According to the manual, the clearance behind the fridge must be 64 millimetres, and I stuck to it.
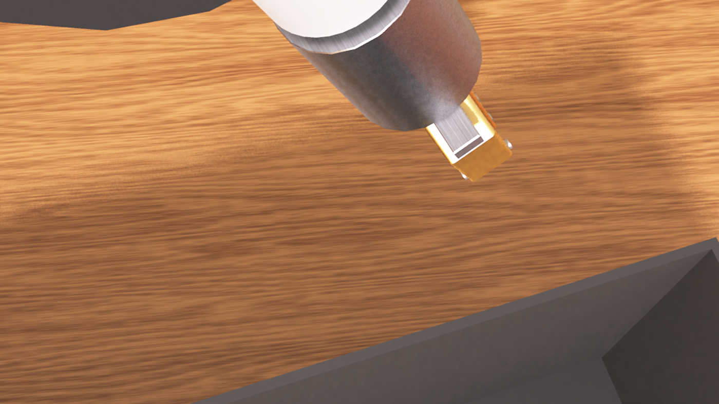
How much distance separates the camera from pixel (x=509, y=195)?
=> 591 millimetres
